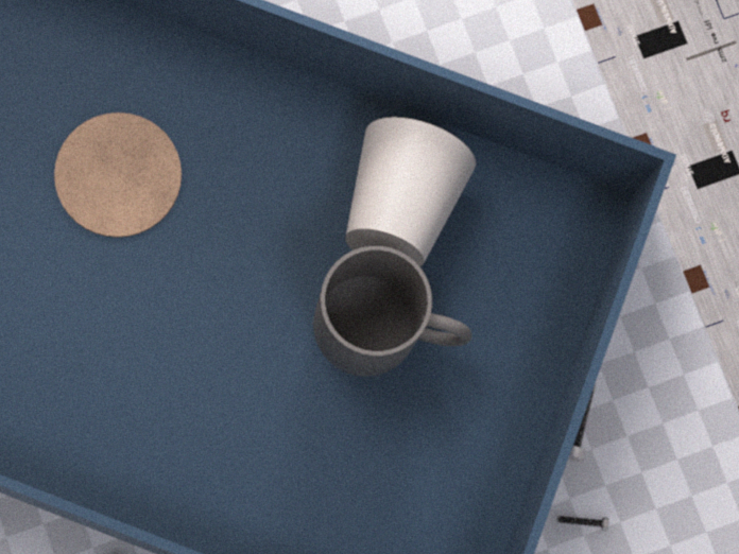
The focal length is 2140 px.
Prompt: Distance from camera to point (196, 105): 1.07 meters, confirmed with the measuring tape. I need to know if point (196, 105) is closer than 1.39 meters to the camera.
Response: yes

